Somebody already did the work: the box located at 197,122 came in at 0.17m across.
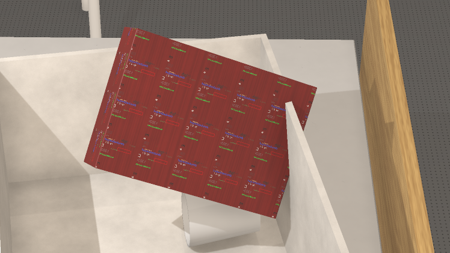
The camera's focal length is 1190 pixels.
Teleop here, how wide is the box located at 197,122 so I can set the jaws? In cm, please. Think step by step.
Physical span = 17.0 cm (as stated)
So the width is 17.0 cm.
